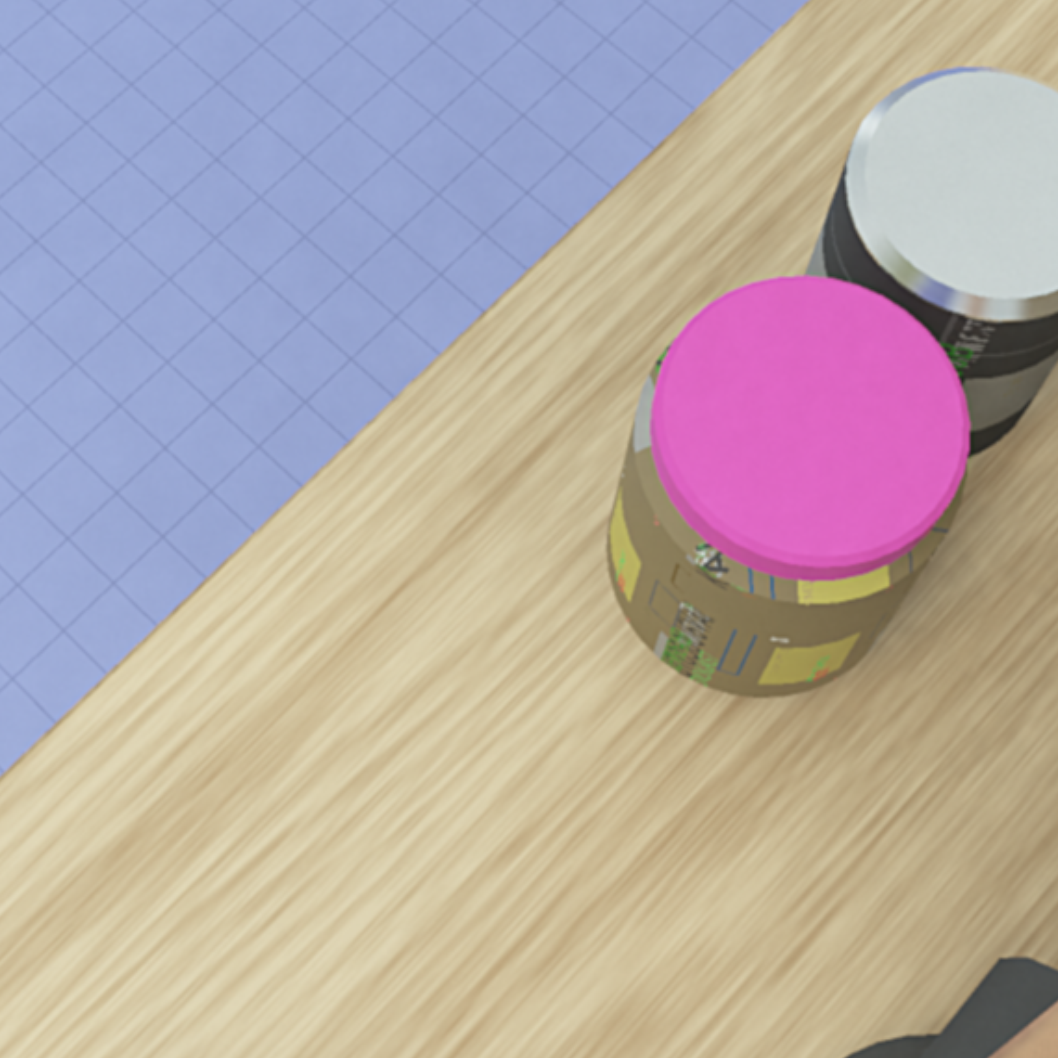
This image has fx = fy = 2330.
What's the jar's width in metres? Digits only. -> 0.081
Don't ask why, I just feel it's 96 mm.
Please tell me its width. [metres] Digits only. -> 0.081
